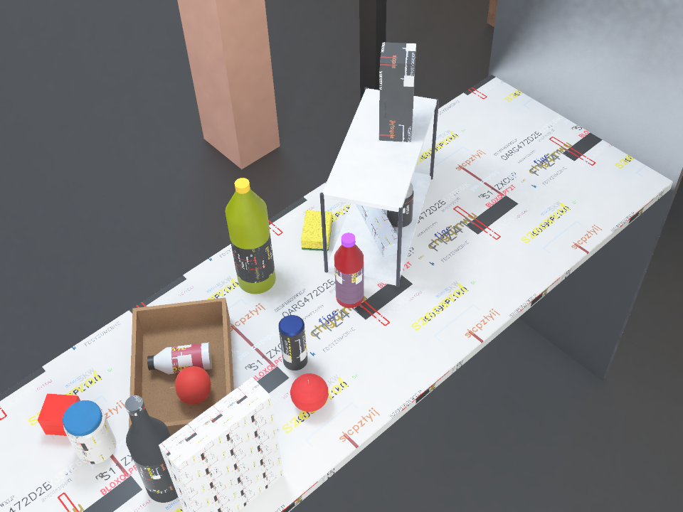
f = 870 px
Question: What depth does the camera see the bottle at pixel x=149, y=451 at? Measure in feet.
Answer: 4.9 ft.

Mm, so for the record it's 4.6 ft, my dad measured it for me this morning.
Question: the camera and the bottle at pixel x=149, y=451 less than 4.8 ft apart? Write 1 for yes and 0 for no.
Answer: 1

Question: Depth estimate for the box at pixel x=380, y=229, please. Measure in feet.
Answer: 6.2 ft.

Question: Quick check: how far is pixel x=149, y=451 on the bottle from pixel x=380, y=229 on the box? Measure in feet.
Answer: 2.4 ft.

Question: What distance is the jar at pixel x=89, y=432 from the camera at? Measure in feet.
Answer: 5 ft.

